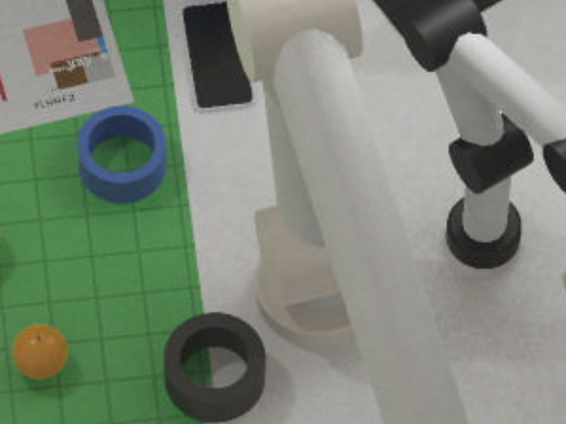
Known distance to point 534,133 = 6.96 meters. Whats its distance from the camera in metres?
6.96
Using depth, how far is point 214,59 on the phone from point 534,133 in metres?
0.71
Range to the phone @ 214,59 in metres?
7.47
